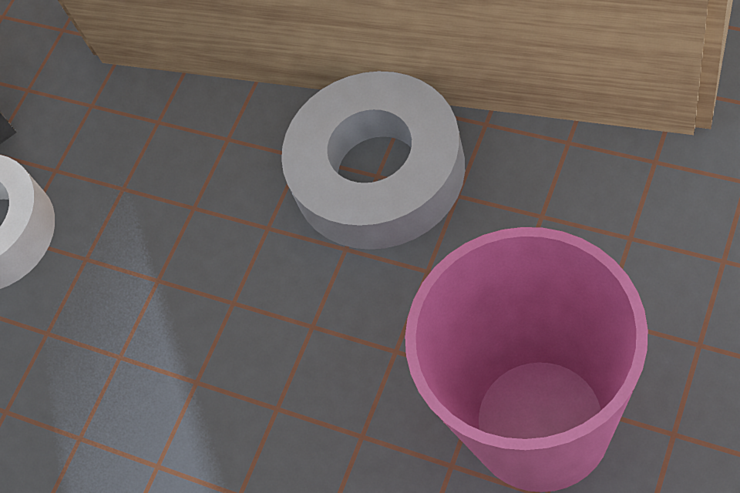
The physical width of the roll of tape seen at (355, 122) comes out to 7 cm.
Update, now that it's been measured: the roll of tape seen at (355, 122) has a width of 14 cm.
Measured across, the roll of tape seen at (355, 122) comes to 14 cm.
